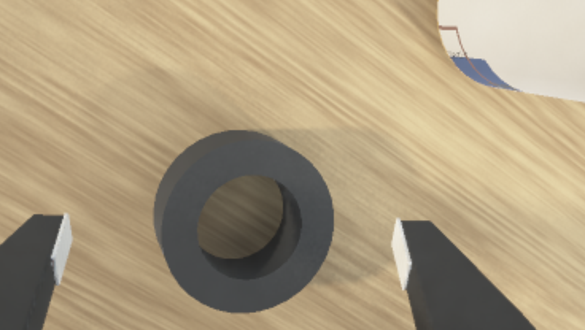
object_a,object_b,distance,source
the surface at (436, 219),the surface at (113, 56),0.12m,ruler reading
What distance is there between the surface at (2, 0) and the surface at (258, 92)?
0.078m

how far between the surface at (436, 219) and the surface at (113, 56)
0.12m

